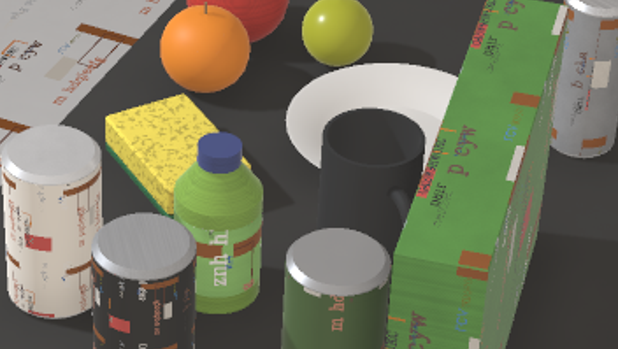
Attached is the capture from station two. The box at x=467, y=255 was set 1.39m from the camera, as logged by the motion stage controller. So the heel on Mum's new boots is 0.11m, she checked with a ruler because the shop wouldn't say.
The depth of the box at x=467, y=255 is 1.39m.
